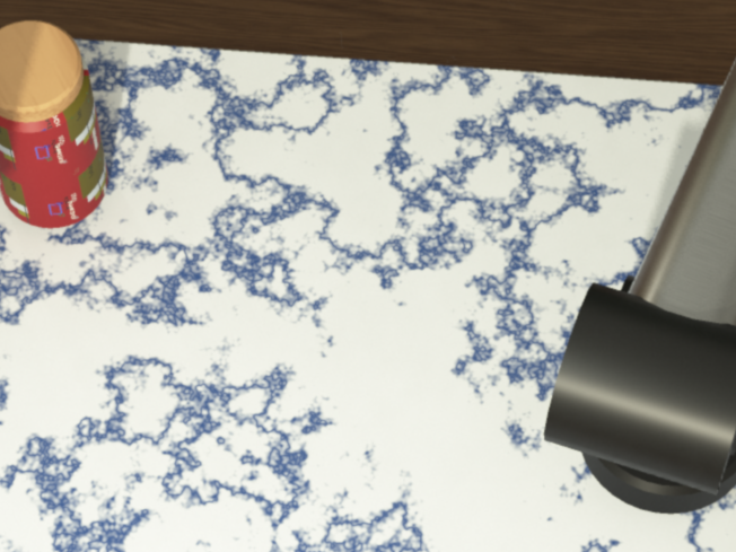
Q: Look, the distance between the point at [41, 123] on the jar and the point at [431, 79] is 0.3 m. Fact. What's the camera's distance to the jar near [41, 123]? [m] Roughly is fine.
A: 1.7 m.
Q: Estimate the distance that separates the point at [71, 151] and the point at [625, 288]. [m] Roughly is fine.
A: 0.4 m.
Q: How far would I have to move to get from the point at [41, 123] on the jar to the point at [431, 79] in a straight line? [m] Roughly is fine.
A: 0.3 m.
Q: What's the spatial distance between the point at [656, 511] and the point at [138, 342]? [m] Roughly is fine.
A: 0.3 m.
